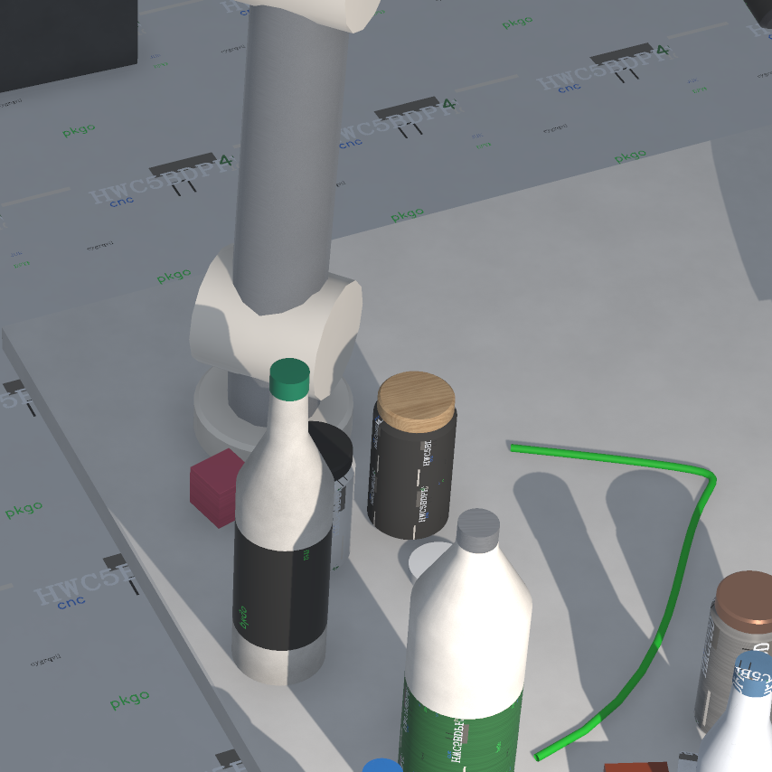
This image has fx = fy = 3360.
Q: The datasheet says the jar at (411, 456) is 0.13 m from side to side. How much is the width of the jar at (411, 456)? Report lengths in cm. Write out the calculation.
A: Real size = 13.0 cm (from the question)
Answer: 13.0 cm
